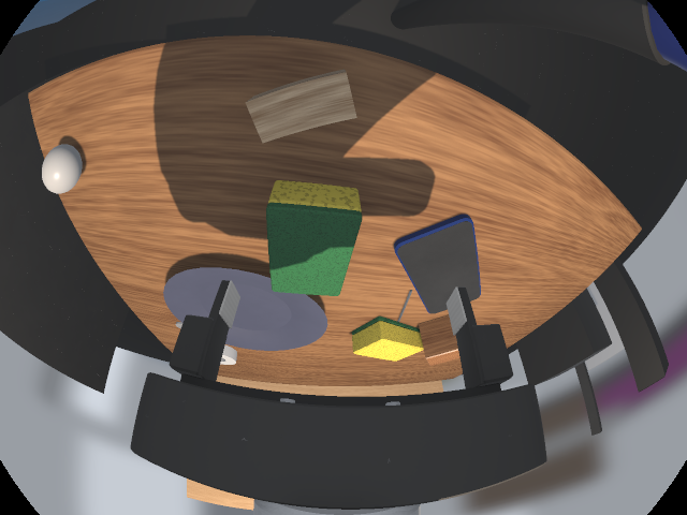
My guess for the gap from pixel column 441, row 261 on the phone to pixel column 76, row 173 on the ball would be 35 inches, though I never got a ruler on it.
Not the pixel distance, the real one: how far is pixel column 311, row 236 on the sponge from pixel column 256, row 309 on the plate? 6.5 inches
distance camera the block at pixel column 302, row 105 4.2 inches
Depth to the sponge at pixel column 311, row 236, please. 6 inches
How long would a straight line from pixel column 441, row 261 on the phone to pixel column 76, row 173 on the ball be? 12.8 inches
